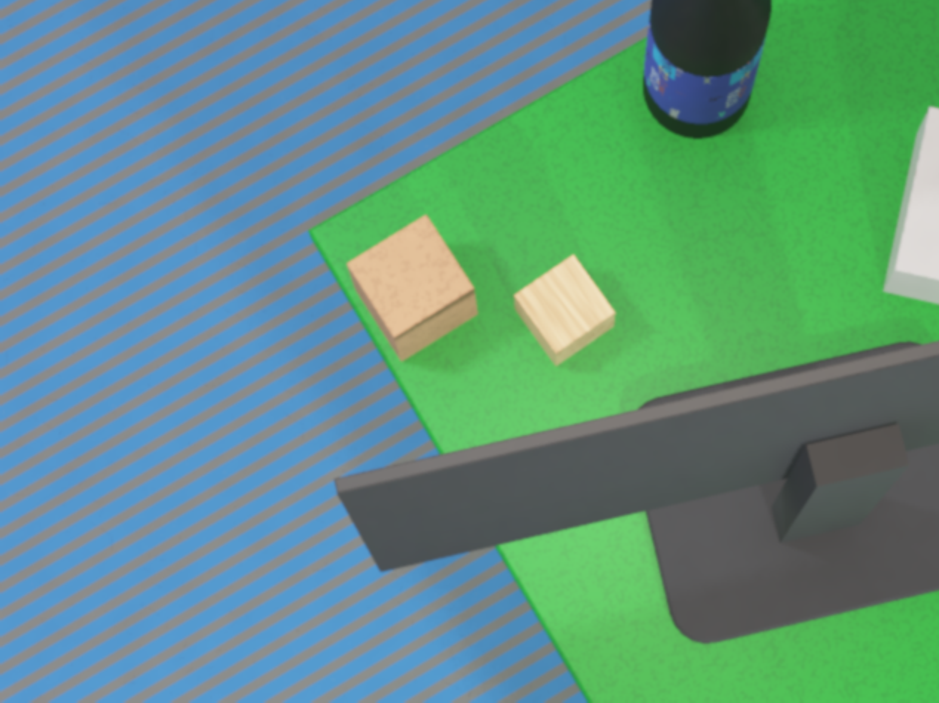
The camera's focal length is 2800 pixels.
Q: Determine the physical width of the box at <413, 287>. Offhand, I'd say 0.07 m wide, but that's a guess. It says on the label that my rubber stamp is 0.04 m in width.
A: 0.06 m
